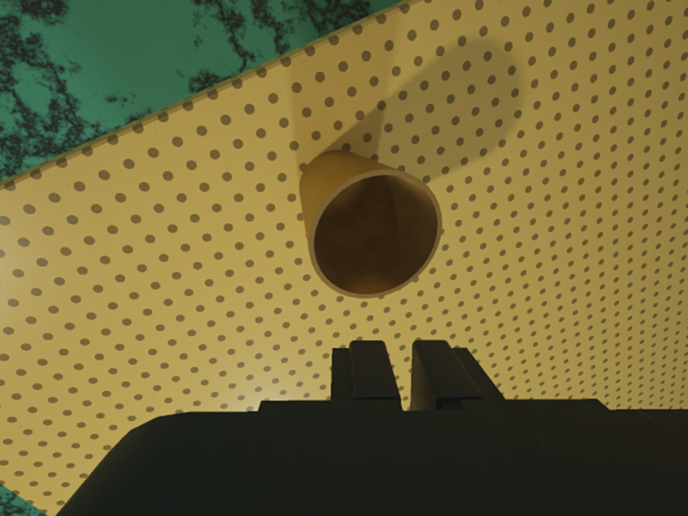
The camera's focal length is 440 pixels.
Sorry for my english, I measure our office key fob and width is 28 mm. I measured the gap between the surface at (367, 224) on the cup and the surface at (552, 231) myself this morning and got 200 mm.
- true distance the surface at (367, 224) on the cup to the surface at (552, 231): 200 mm
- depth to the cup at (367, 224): 325 mm
